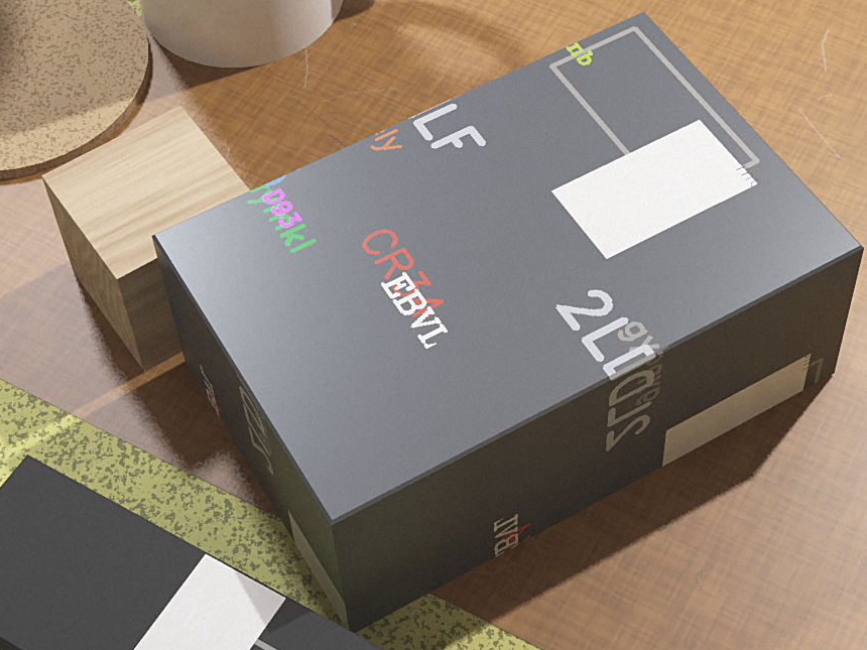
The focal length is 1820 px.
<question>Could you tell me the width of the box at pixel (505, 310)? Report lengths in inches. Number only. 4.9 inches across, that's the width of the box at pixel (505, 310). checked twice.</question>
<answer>4.9</answer>
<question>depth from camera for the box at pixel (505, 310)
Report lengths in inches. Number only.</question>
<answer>19.5</answer>
